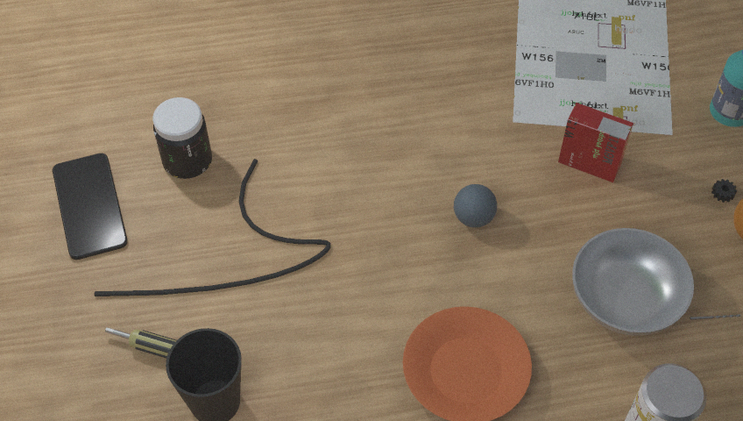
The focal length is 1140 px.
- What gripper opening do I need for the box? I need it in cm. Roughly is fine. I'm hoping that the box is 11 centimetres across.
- Just about 8 centimetres.
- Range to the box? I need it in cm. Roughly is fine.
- It's roughly 141 centimetres from the lens.
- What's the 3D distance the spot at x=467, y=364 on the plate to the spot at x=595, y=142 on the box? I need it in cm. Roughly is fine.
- Around 33 centimetres.
